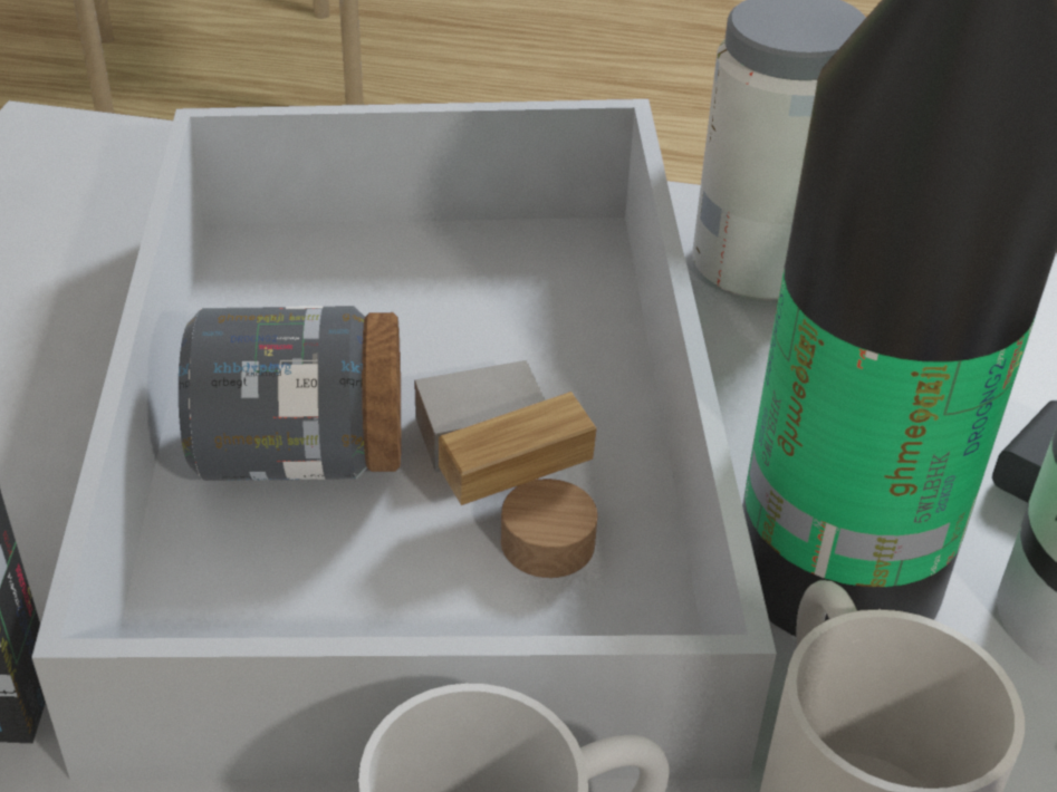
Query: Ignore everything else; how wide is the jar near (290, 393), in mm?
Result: 97 millimetres
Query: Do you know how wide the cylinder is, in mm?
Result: 41 millimetres
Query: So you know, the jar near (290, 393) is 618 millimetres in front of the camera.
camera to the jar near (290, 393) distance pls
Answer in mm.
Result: 618 millimetres
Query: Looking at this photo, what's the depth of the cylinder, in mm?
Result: 614 millimetres
